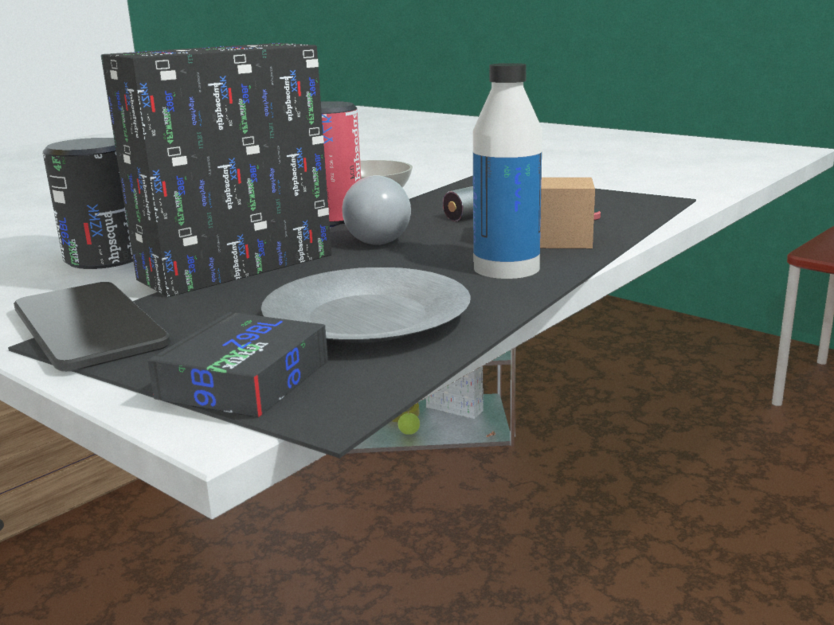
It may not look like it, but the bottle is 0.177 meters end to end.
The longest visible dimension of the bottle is 0.177 meters.
